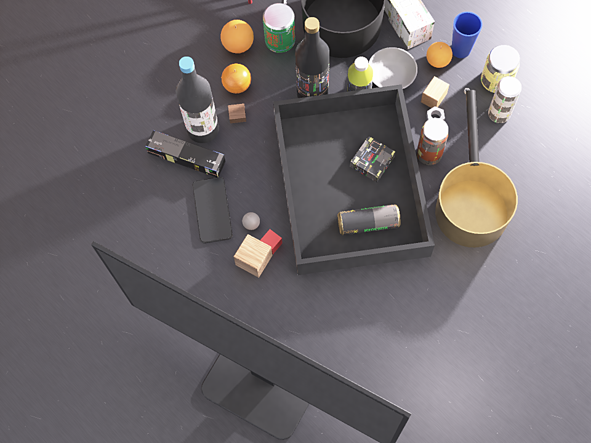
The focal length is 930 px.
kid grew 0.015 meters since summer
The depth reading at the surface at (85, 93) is 2.3 meters.
